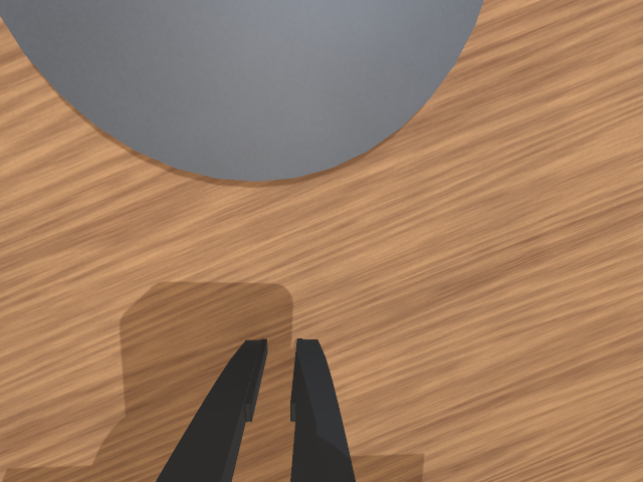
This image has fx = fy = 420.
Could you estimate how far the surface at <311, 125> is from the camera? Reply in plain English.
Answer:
I'd say 3.6 inches.
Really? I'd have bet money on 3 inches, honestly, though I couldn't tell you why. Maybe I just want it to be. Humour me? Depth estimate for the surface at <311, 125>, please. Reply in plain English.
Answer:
That's 3.6 inches.
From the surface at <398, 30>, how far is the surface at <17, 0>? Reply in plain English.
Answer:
Around 2.9 inches.
